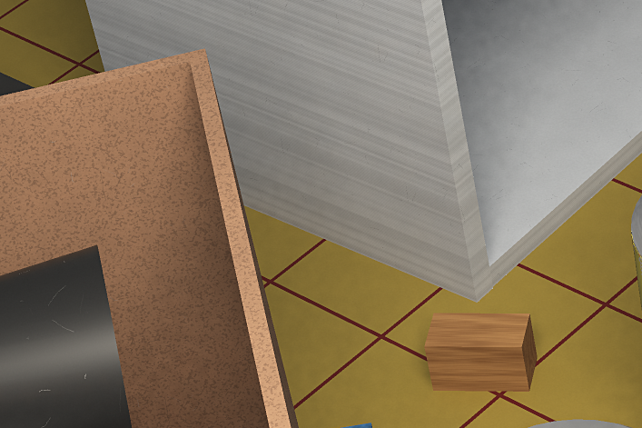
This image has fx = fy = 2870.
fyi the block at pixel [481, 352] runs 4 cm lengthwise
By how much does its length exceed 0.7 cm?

3.3 cm.

